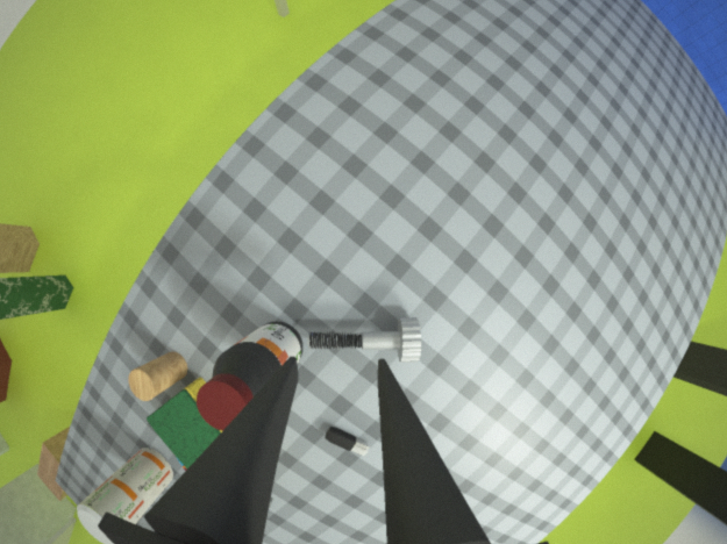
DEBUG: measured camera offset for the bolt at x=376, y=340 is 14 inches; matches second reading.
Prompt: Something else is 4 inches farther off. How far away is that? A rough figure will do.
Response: That comes to 18 inches.

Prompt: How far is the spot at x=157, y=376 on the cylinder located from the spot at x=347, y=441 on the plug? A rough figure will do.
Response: I get 10 inches.

